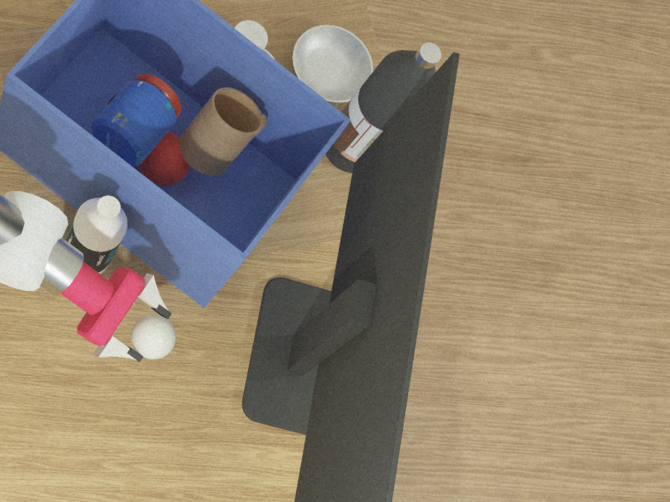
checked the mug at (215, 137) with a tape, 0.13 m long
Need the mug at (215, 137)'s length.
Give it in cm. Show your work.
Real size = 13.0 cm (from the question)
There's nothing to calculate: the length is 13.0 cm.
